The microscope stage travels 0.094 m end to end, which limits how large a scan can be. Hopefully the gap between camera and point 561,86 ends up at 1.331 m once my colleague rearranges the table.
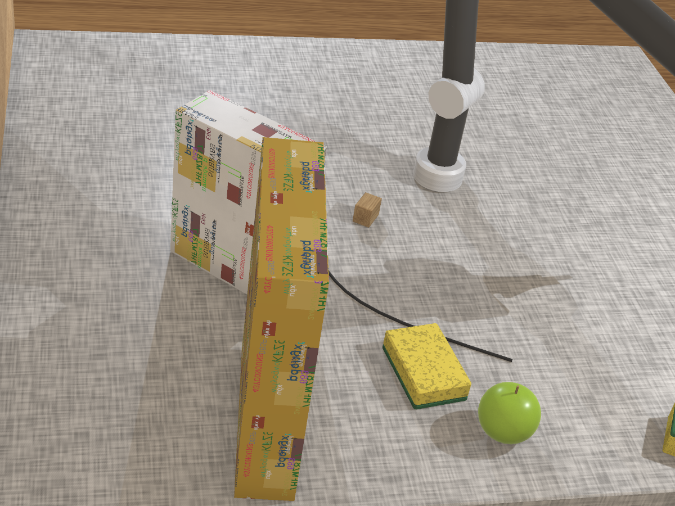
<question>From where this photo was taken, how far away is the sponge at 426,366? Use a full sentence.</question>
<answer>The camera is separated from the sponge at 426,366 by 1.185 m.</answer>
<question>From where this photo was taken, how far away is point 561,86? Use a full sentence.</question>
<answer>Seen from the camera, point 561,86 lies at a depth of 1.75 m.</answer>
